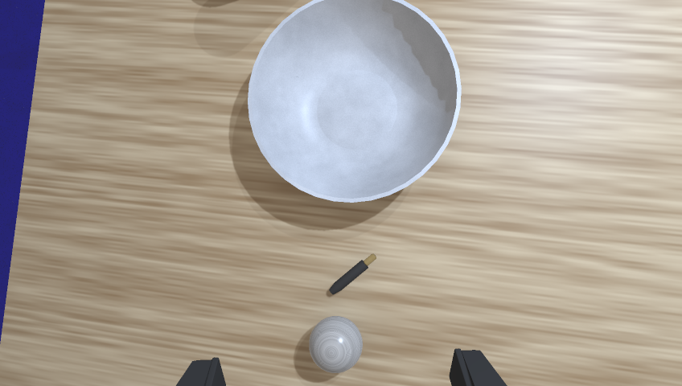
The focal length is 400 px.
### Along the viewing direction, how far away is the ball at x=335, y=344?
approx. 30.3 cm

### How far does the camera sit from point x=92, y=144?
approx. 38.7 cm

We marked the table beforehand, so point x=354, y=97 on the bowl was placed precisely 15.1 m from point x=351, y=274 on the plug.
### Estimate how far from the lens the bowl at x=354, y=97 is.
approx. 34.9 cm

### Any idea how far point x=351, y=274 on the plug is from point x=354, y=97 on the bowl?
It looks closer to 15.1 cm, so I'd double-check that 15.1 m.

